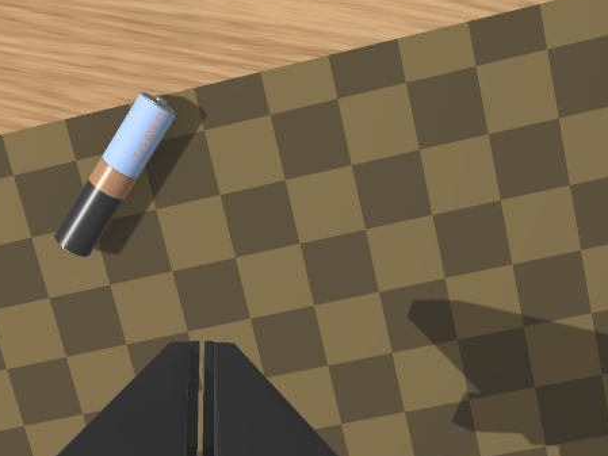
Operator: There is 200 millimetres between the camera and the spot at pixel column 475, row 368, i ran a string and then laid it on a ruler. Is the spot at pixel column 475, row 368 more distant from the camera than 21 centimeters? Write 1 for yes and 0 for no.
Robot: 0
